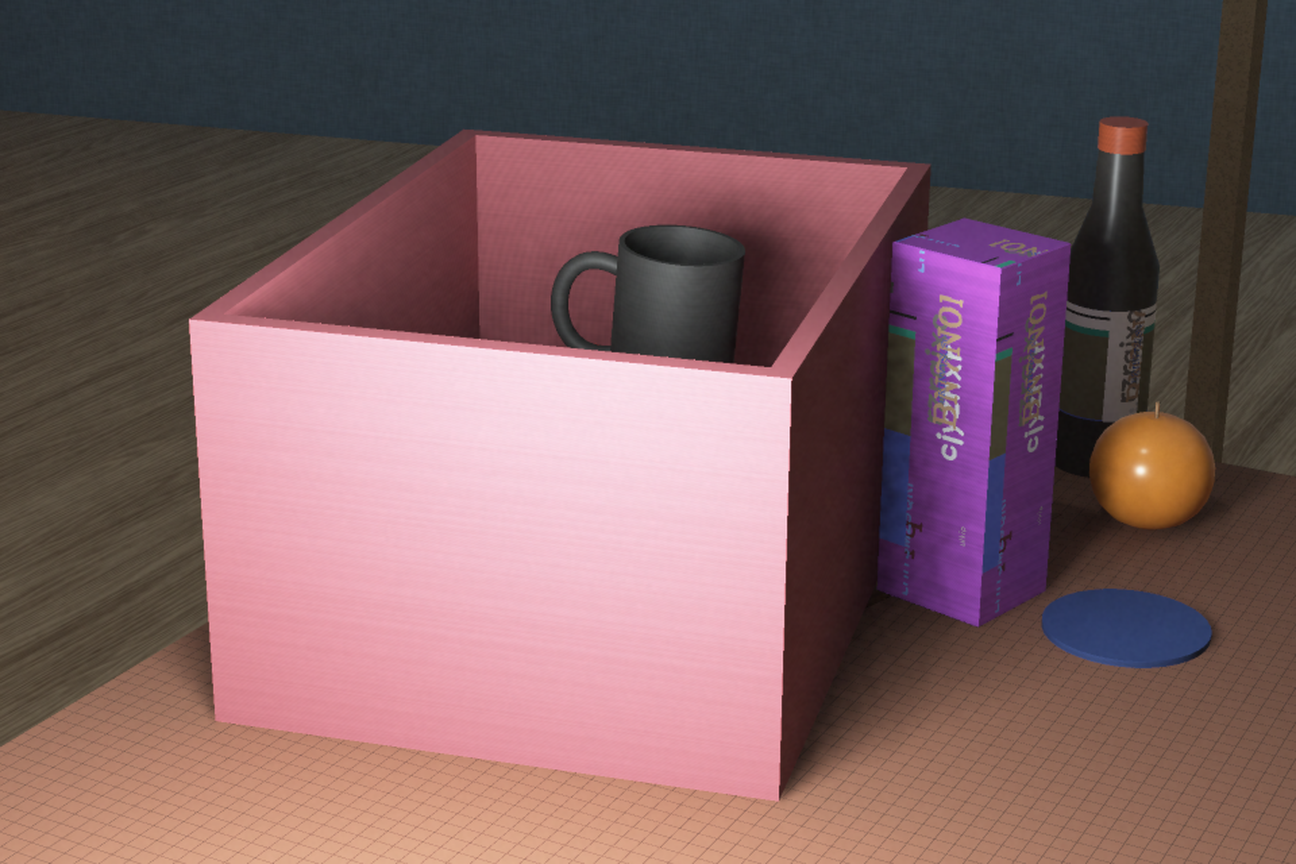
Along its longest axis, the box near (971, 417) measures 22 cm.
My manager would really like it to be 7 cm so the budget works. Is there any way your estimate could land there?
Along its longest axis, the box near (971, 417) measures 22 cm.
